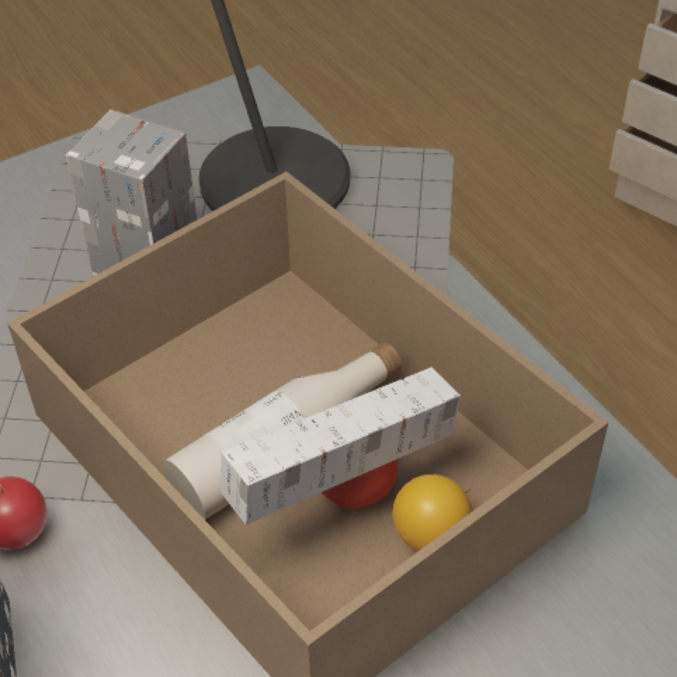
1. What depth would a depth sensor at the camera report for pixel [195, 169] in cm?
I'd estimate 136.6 cm.
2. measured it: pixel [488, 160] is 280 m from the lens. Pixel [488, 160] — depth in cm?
Roughly 282.2 cm. The 280 m figure must have the wrong number or unit.
